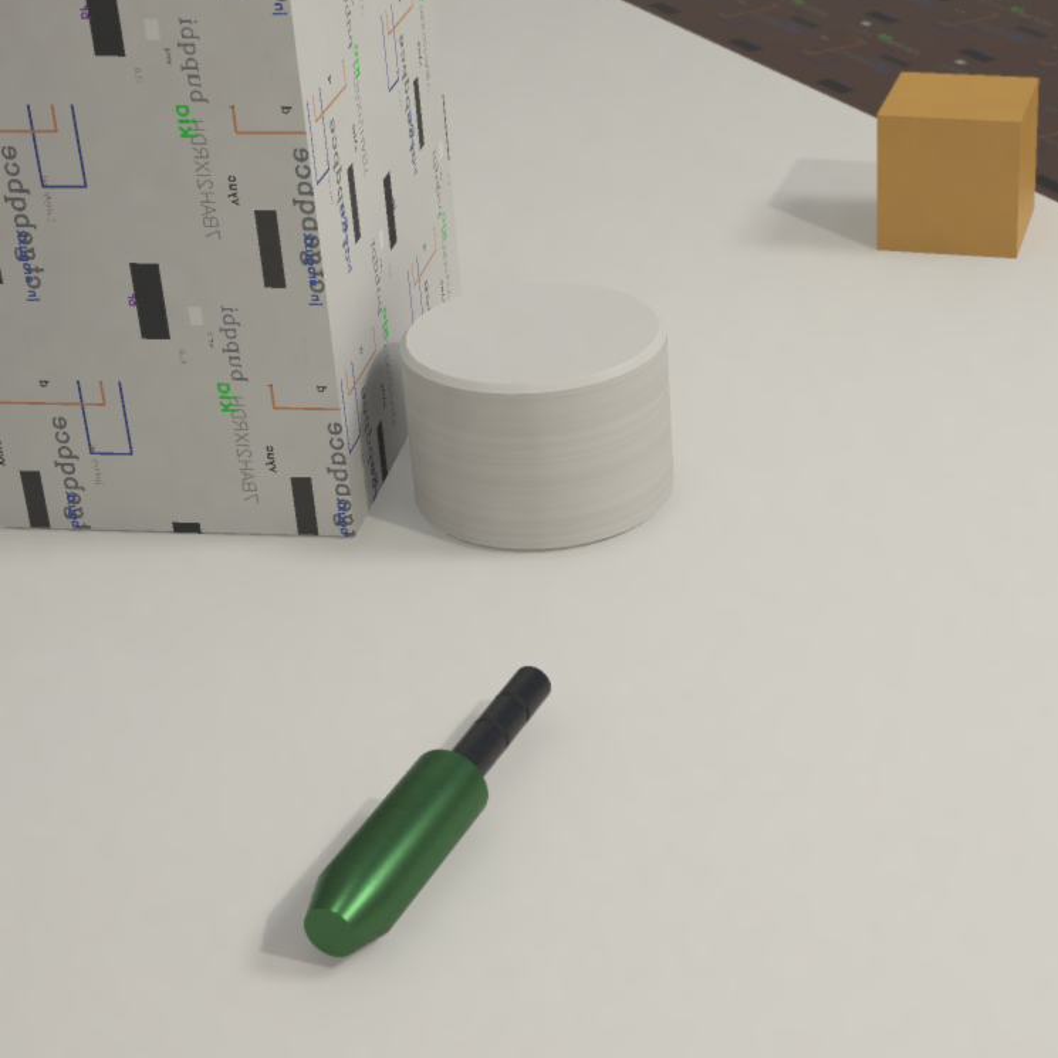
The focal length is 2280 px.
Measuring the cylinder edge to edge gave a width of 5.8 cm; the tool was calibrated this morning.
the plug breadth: 1.5 cm
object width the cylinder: 5.8 cm
